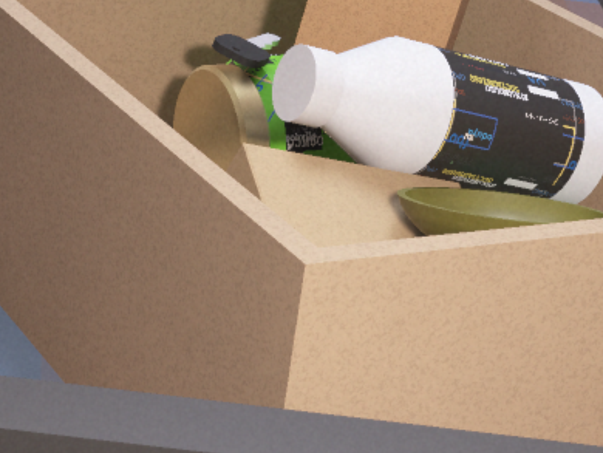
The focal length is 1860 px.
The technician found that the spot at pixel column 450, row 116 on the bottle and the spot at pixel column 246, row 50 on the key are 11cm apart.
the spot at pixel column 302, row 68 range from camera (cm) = 54
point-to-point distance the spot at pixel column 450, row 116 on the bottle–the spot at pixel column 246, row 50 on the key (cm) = 11
